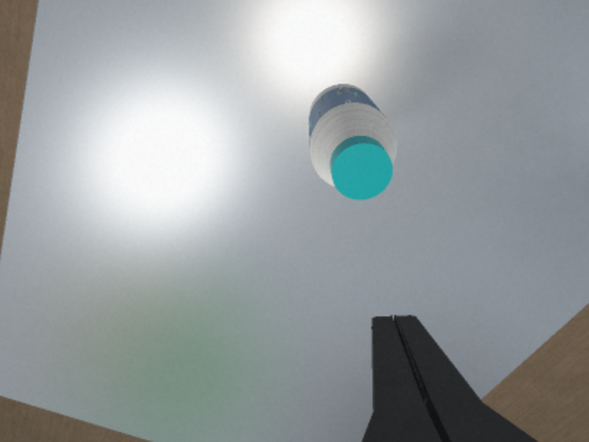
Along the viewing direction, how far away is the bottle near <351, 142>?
Roughly 18.3 cm
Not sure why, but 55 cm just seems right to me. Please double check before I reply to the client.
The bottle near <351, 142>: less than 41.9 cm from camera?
Yes
